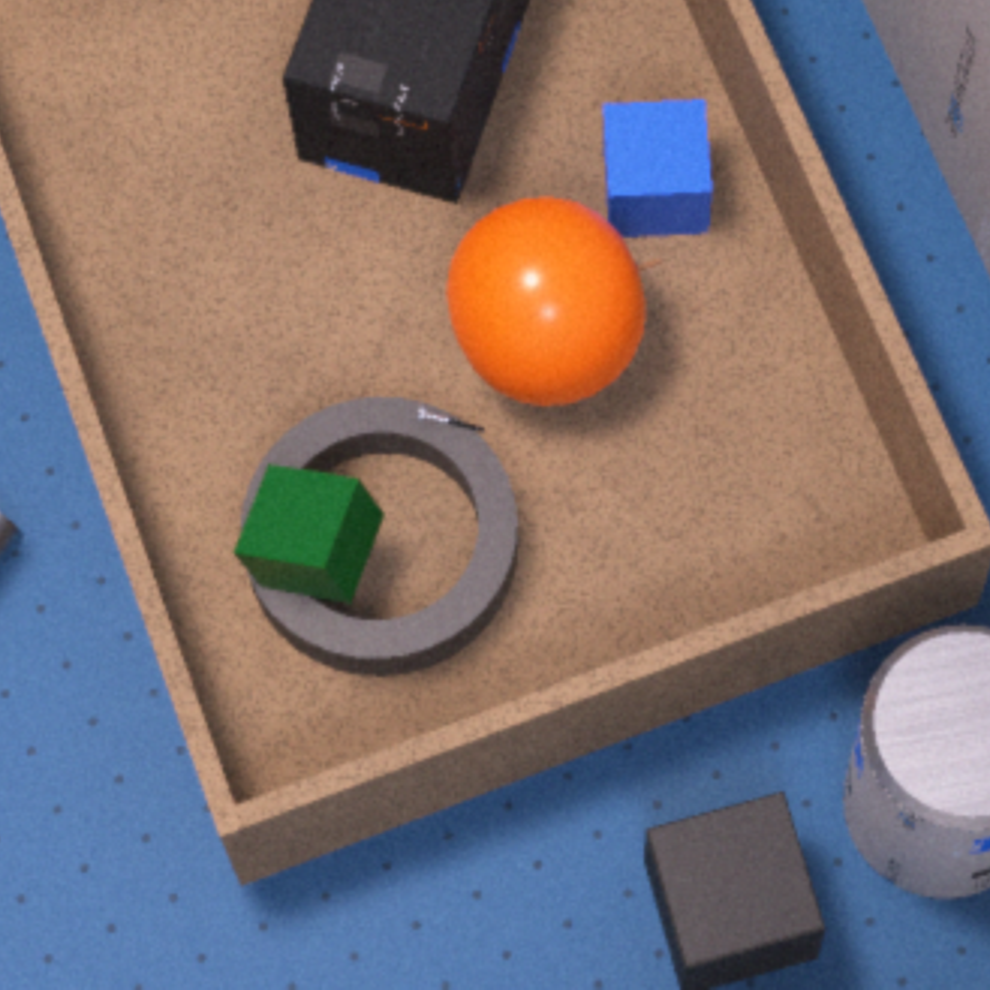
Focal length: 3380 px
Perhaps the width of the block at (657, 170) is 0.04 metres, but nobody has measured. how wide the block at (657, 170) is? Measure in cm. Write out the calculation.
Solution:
Depth ~ 133.2 cm
Edges: (605, 171), (707, 166)
Size in pixels = sqrt((707 - 605)**2 + (171 - 166)**2) = 102 px
Actual size = depth * size in pixels / focal length = 133.2 * 102 / 3380 = 4.0 cm
